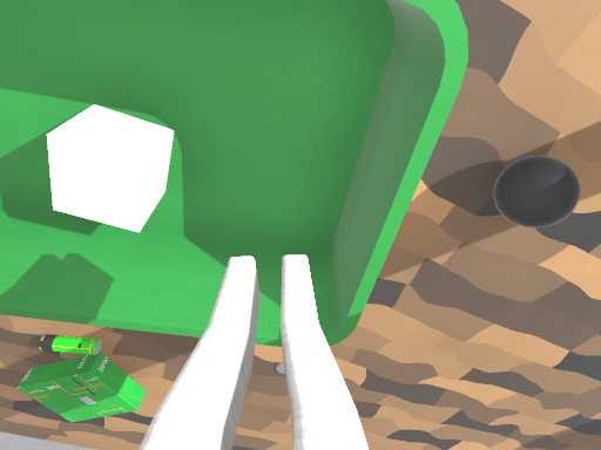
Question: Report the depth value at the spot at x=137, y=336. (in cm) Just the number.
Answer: 33

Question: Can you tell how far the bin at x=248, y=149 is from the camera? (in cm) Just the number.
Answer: 21.2

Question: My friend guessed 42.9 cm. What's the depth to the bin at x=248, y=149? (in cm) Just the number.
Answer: 21.2

